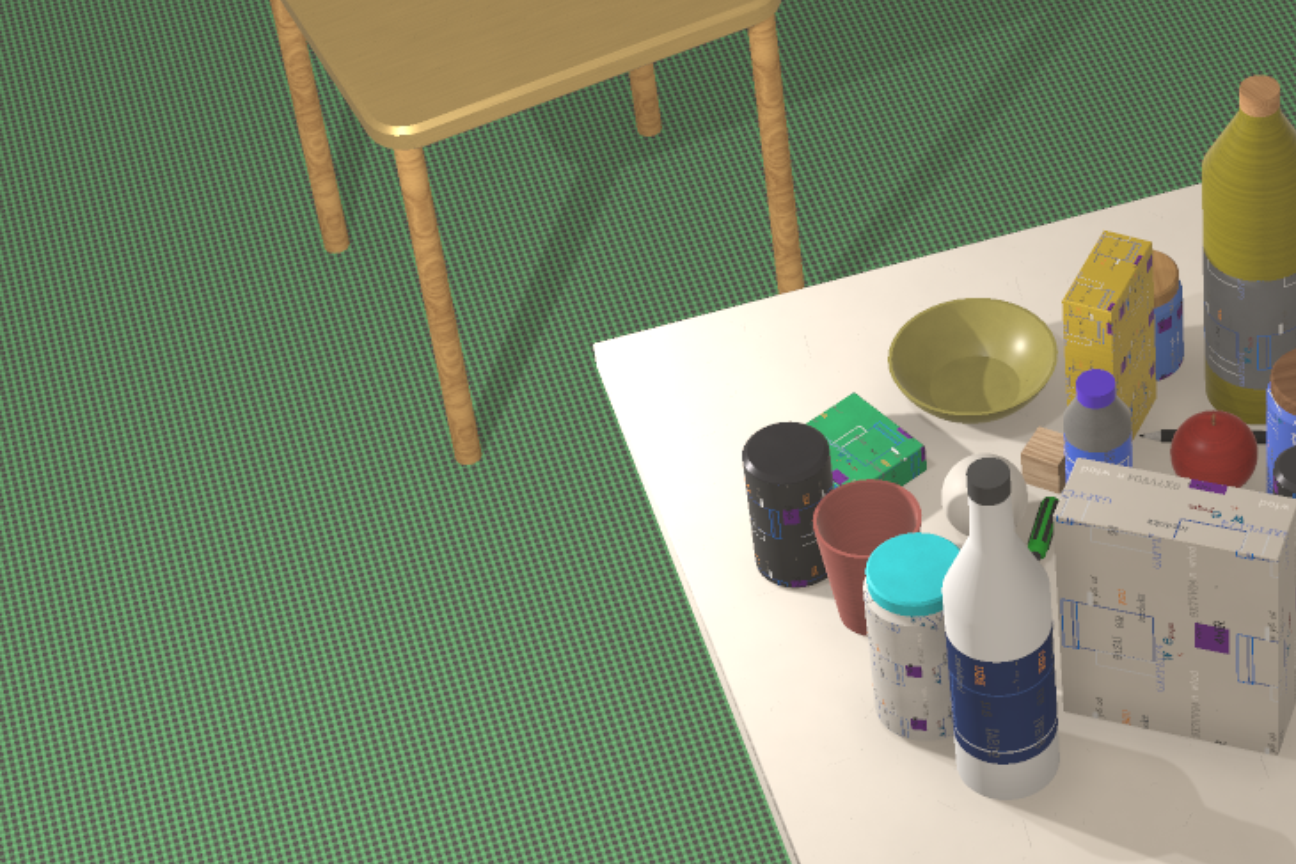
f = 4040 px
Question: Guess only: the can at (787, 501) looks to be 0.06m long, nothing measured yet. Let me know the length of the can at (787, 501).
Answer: 0.13m

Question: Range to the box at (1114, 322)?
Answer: 3.06m

